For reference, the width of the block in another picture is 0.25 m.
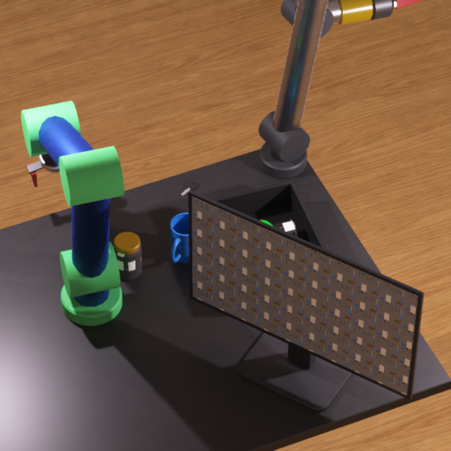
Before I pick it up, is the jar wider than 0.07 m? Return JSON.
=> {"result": false}
